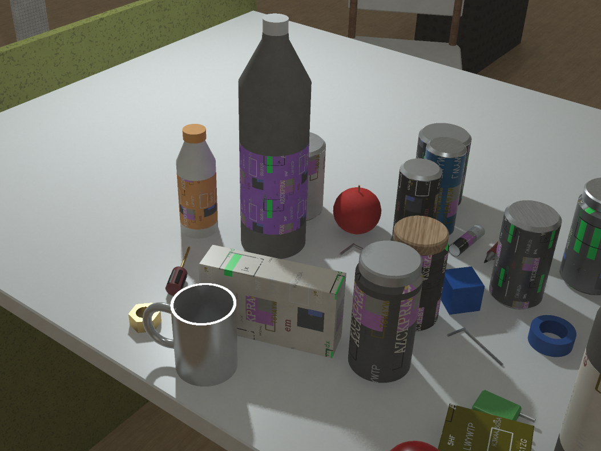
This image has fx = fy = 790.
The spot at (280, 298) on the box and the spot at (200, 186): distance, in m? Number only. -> 0.238
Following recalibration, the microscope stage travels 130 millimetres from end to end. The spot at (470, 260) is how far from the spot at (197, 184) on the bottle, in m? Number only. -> 0.374
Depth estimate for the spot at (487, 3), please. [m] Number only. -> 3.7
